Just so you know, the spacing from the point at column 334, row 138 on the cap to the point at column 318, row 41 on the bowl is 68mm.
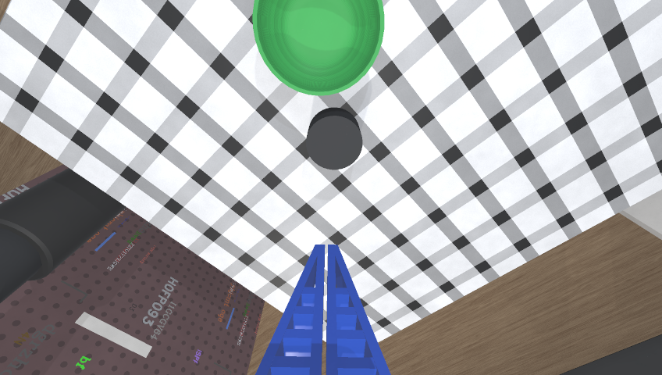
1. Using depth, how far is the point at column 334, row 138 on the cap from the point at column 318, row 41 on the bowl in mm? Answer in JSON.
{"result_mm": 68}
